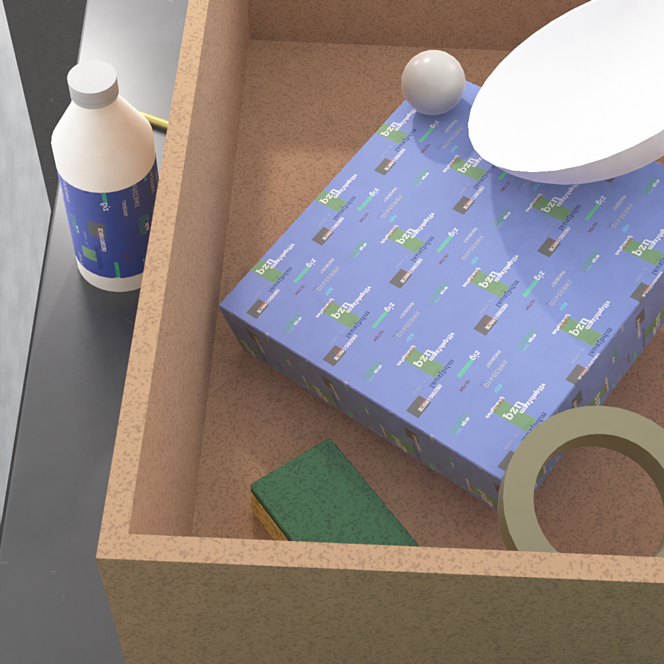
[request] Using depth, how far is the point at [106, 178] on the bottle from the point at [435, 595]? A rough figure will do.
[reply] 38 cm.
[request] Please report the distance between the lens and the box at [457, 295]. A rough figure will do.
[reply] 76 cm.
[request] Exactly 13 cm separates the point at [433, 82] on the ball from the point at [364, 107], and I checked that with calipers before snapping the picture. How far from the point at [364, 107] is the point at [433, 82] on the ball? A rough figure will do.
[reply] 13 cm.
